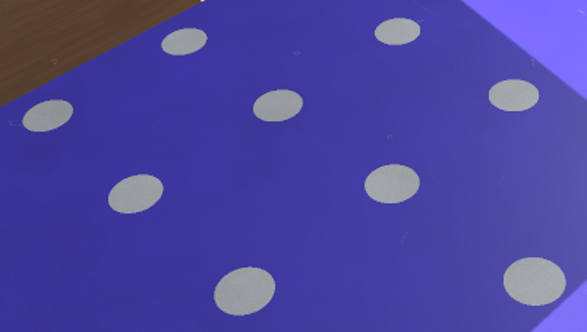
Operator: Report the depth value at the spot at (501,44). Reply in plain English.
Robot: The distance from the camera to the spot at (501,44) is 31 cm.
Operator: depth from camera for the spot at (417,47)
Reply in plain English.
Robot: The spot at (417,47) is at a depth of 31.6 cm.
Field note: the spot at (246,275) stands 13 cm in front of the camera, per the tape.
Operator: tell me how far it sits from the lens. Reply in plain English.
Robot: The range from the camera to the spot at (246,275) is 13 cm.
